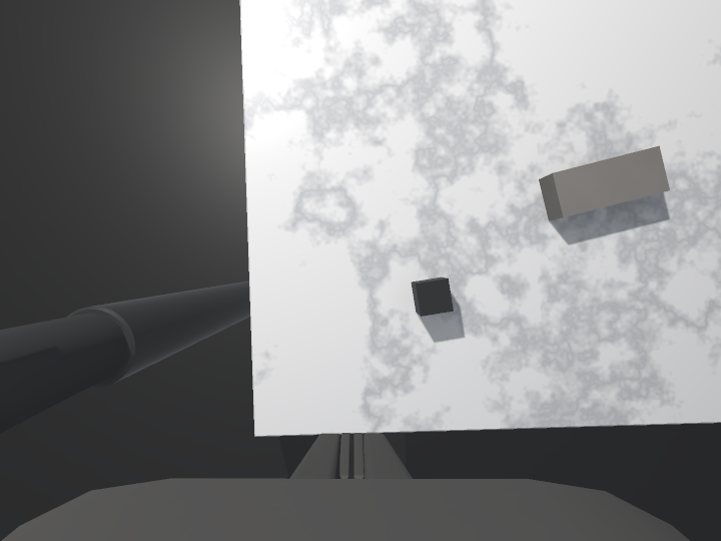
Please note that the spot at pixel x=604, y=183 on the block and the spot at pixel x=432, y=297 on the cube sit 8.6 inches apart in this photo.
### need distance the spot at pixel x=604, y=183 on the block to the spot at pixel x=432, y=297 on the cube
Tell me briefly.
No need to estimate: it's 8.6 inches.

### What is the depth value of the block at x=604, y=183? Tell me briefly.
That's 15.6 inches.

